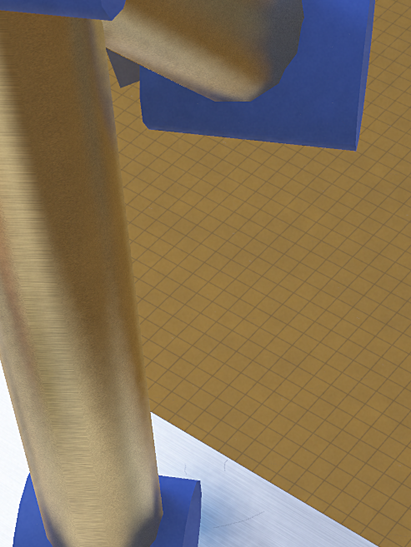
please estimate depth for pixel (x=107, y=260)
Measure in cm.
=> approx. 78.3 cm
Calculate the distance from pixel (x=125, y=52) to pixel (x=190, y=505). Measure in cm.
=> approx. 42 cm
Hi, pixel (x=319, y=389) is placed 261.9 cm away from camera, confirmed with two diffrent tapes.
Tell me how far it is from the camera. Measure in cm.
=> 261.9 cm
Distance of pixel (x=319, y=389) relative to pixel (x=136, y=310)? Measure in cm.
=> approx. 170.5 cm
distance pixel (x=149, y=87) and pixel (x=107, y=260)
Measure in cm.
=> approx. 10.2 cm
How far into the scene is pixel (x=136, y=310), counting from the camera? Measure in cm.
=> approx. 93.5 cm
